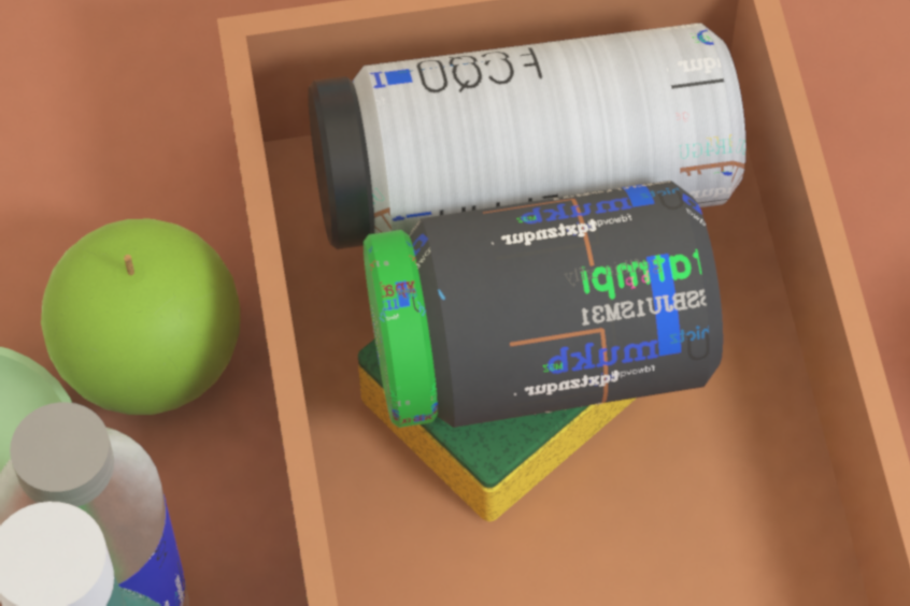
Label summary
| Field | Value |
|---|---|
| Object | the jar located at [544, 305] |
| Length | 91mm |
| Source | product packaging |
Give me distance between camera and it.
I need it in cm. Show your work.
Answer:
Real size ≈ 9.1 cm, as given
Edges: (375, 332), (717, 278)
Apparent size = sqrt((717 - 375)^2 + (332 - 278)^2) = 346 px
Focal length ≈ 2660 px
Depth = focal length * real size / apparent size = 2660 * 9.1 / 346 = 70.0 cm
